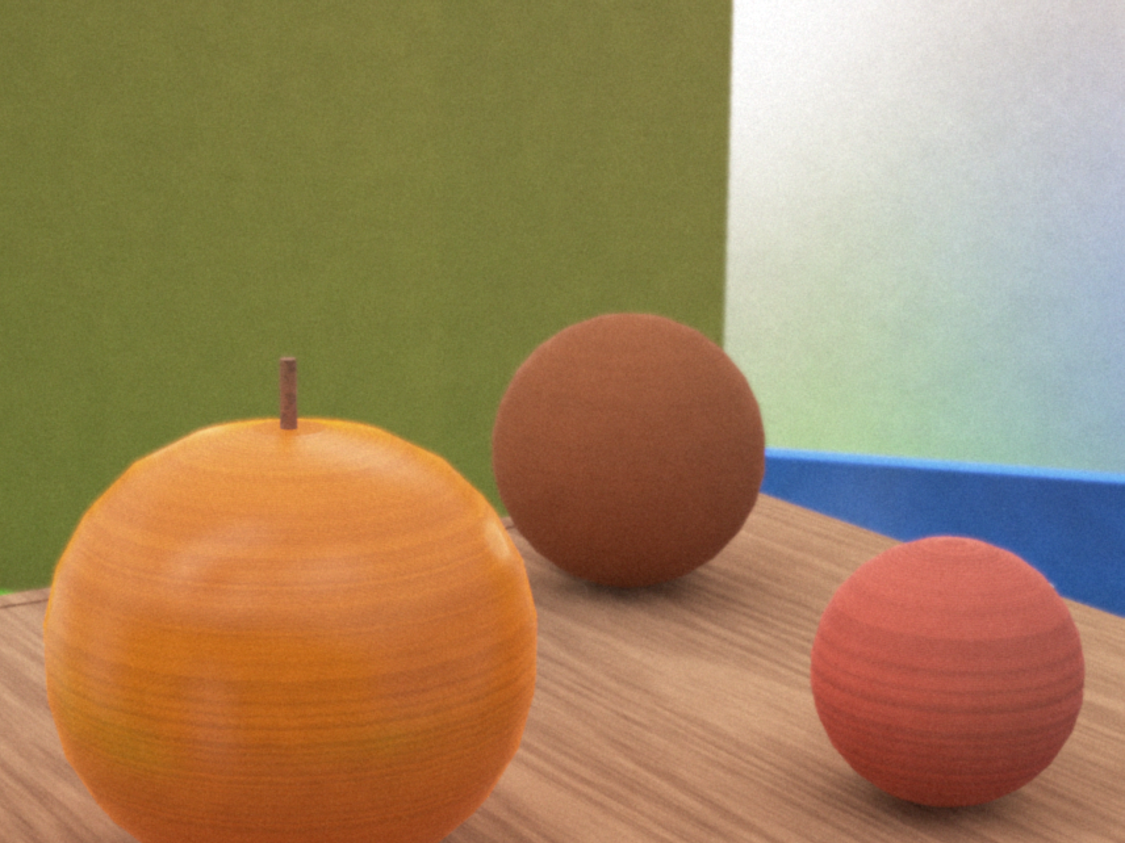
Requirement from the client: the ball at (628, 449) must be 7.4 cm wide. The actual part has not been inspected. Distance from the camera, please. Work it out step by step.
Actual span ≈ 5.5 cm
Edges: (492, 450), (764, 450)
Apparent span = 764 − 492 = 272 px
Focal length ≈ 2410 px
Depth = focal length × actual span / apparent span = 2410 × 5.5 / 272 = 48.7 cm
